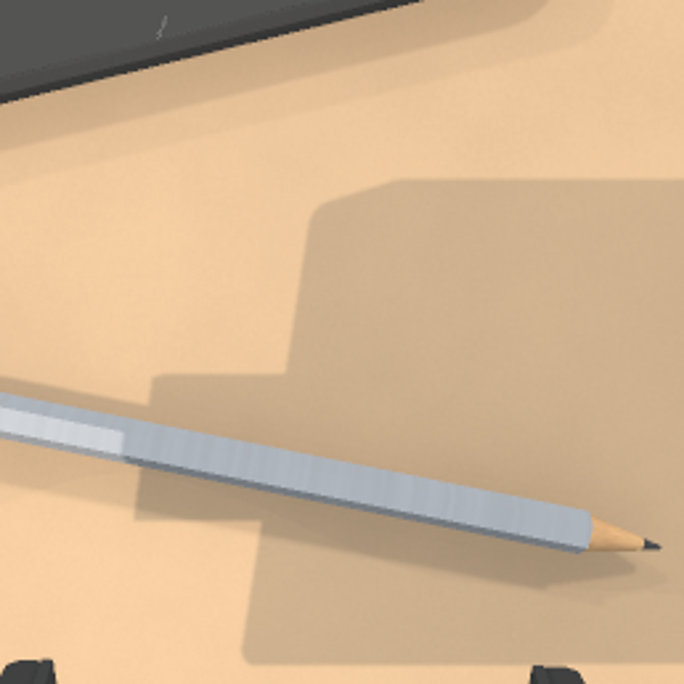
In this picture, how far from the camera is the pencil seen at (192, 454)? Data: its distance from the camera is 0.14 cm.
It looks closer to 0.14 m, so I'd double-check that 0.14 cm.
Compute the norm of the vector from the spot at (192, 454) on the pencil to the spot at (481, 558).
My estimate is 0.05 m.
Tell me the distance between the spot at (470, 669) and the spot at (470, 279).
Around 0.07 m.
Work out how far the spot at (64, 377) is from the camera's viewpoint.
Its depth is about 0.15 m.
